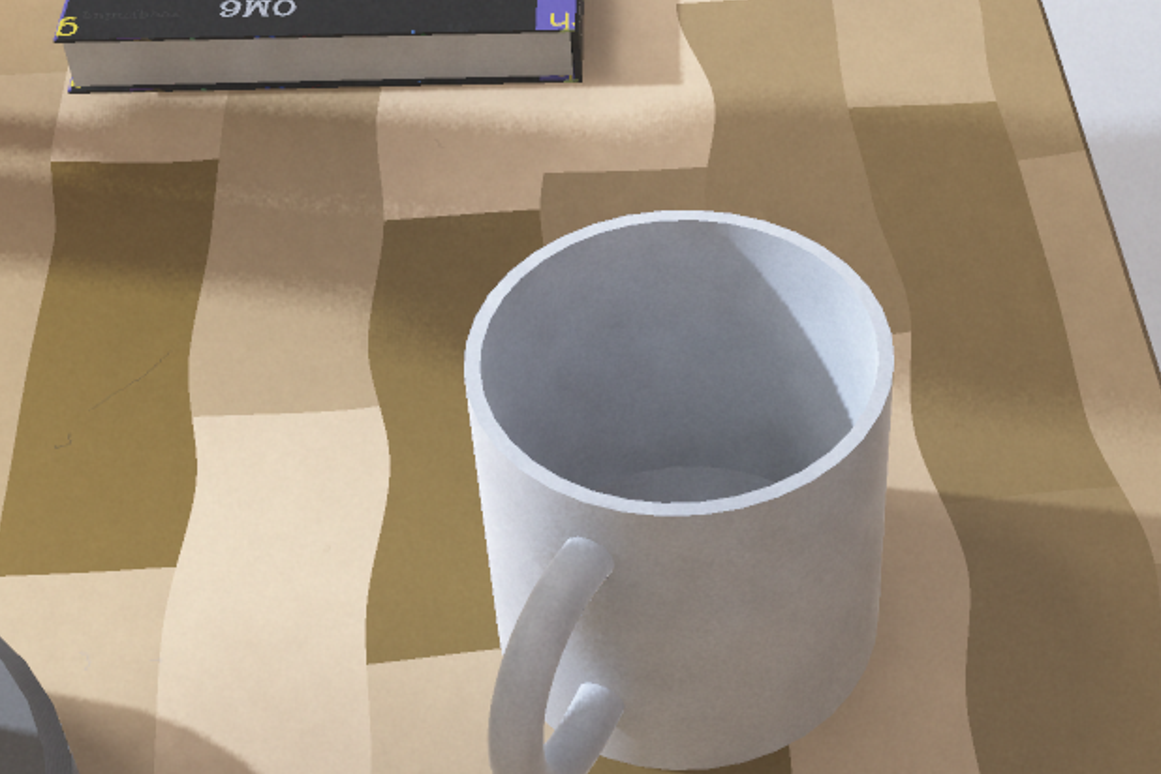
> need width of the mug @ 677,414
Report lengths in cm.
About 7.7 cm.
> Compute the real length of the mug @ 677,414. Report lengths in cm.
About 11.3 cm.
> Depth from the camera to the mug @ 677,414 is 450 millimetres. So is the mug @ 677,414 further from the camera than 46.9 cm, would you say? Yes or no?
No.
